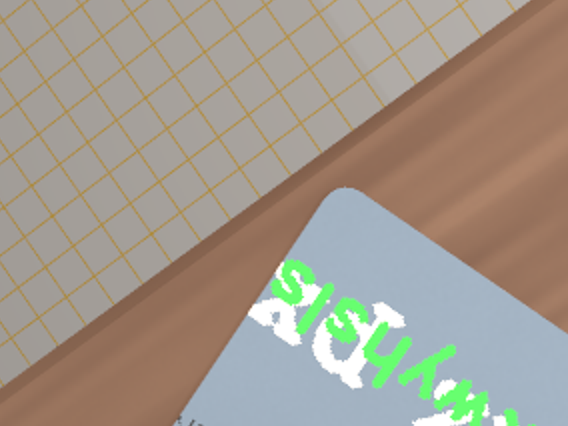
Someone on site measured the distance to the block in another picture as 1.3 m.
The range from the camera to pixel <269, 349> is 0.14 m.
